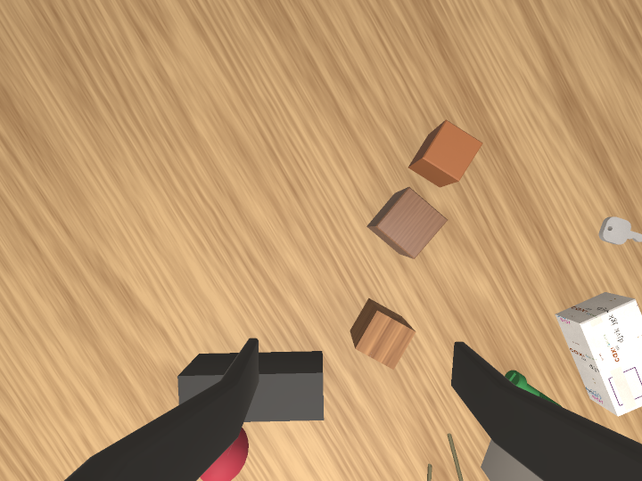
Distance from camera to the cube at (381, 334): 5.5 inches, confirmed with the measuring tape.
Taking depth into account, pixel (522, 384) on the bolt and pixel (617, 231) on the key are 4.4 inches apart.
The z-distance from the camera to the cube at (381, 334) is 5.5 inches.
